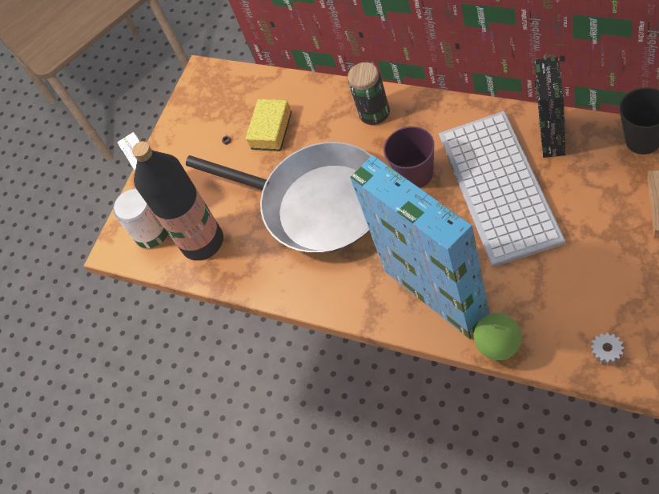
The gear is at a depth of 1.52 meters.
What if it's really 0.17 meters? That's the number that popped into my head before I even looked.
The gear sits 1.52 meters from the camera.
